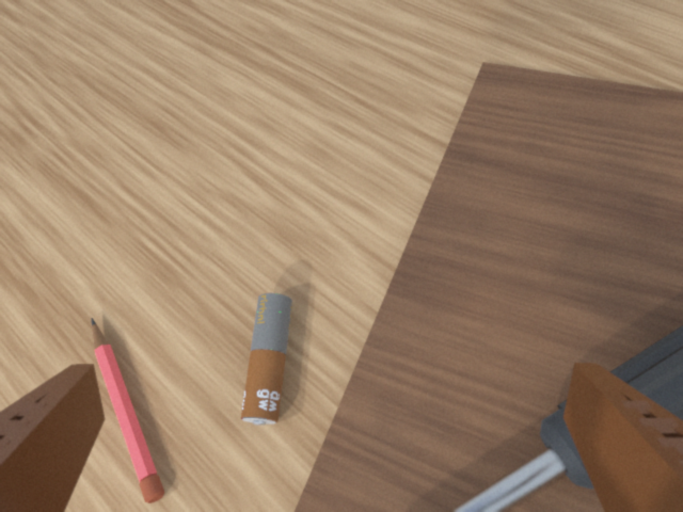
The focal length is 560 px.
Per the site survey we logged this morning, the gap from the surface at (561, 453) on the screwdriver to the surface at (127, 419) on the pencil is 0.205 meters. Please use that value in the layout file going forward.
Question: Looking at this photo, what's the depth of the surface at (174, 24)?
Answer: 0.422 meters from the camera.

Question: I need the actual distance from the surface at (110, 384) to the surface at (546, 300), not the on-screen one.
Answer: It comes to 0.226 meters.

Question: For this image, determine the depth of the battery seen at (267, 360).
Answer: 0.272 meters.

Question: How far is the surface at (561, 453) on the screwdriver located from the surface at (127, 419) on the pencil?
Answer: I'll go with the given 0.205 meters.

